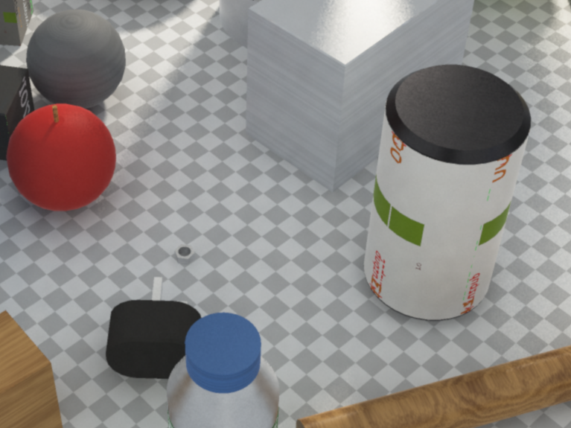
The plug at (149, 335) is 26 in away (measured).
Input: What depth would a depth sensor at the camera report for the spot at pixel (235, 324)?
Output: 22 in.
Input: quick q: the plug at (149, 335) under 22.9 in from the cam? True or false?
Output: False.
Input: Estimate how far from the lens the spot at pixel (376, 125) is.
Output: 31.1 in.
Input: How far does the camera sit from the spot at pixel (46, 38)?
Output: 31.3 in.
